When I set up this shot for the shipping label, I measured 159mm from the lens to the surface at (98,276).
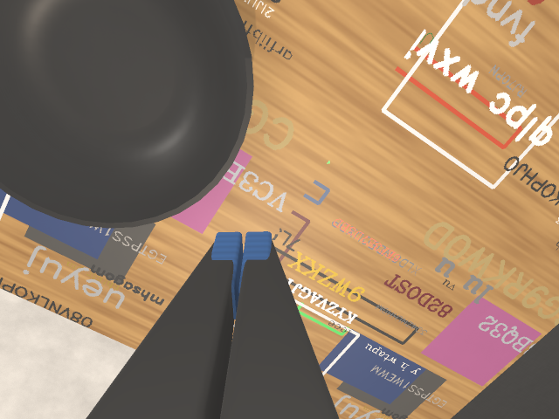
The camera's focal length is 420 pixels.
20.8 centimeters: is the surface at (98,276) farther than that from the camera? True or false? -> False
